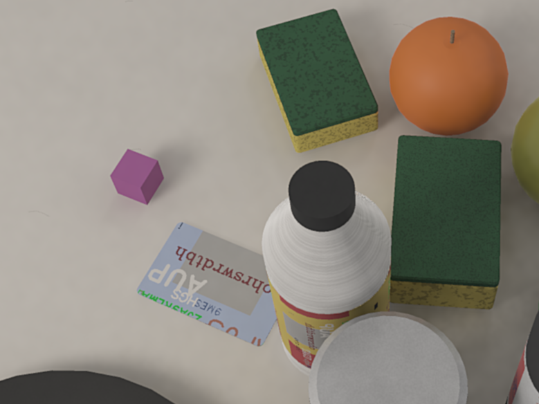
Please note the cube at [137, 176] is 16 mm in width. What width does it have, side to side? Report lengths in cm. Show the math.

Actual size = 1.6 cm (your figure)
There's nothing to calculate: the width is 1.6 cm.
